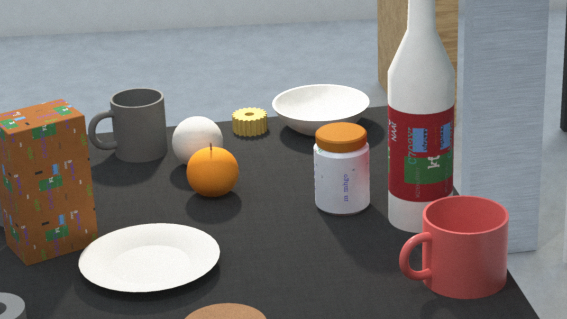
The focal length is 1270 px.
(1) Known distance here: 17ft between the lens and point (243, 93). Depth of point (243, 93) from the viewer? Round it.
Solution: 17ft.
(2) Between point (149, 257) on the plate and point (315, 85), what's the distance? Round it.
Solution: 2ft.
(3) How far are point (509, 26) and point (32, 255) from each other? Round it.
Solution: 7ft.
